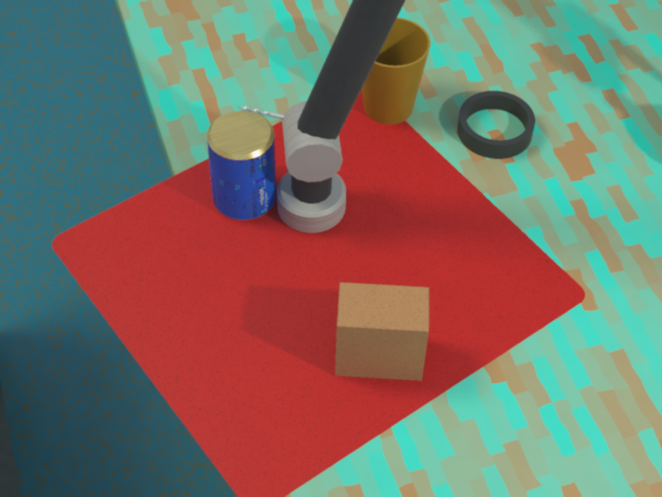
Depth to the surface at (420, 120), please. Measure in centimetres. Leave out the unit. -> 146.8
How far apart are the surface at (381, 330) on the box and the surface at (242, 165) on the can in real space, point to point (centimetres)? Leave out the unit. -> 25.4
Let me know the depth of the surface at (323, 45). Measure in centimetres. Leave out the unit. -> 155
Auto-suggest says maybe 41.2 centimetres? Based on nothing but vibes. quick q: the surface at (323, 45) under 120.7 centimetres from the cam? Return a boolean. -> false
